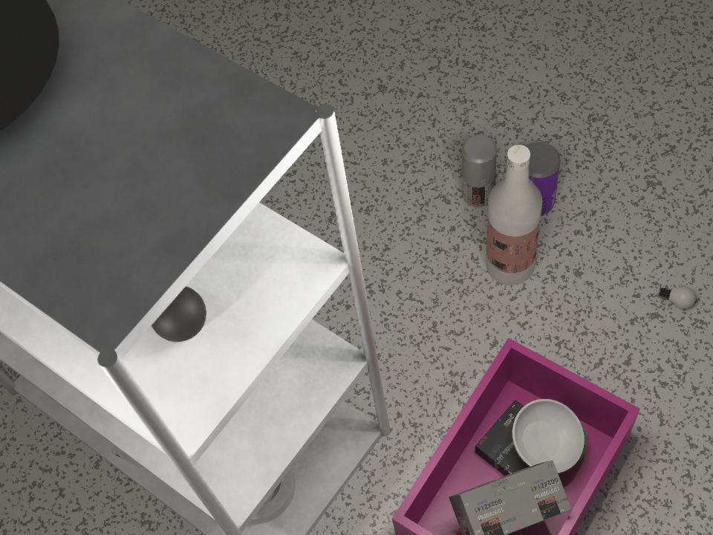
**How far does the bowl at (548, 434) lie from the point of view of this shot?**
147.8 cm.

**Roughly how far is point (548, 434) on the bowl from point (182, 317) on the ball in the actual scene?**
64.9 cm.

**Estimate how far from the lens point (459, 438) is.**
145.7 cm.

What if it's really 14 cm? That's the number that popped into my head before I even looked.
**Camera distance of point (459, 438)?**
145.7 cm.

